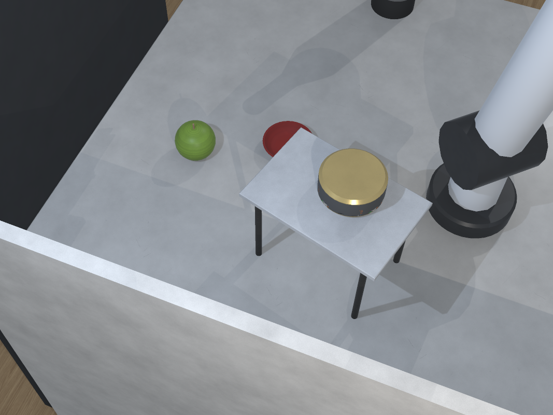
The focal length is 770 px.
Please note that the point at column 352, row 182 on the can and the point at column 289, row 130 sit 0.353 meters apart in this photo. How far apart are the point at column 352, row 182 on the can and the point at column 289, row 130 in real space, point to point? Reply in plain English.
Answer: I get 0.353 meters.
